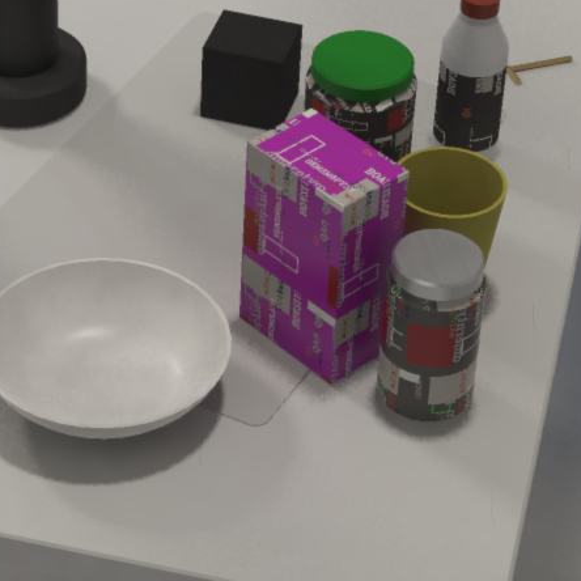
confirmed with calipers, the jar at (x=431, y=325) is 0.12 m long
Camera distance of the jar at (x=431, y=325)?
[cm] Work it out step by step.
Real size ~ 12.0 cm (given)
Edge pixels: (420, 420), (441, 229)
Size in the image = sqrt((441 - 420)**2 + (420 - 229)**2) = 192 px
Focal length ~ 2480 px
Depth = focal length * real size / size in the image = 2480 * 12.0 / 192 = 155.0 cm
